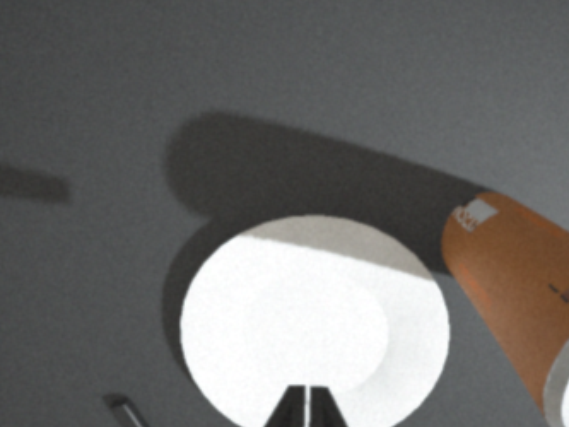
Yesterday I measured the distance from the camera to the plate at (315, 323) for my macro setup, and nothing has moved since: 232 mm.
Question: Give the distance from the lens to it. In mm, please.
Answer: 232 mm.

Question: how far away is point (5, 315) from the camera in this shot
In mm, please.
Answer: 259 mm.

